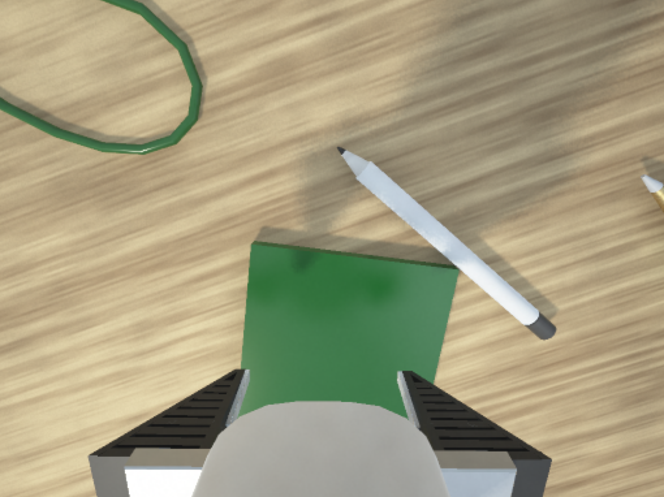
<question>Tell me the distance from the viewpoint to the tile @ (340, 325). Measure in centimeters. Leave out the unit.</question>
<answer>16.6</answer>
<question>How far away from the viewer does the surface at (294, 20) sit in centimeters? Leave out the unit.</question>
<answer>14.2</answer>
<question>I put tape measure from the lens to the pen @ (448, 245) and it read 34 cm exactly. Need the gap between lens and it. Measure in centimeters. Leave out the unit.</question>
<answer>34</answer>
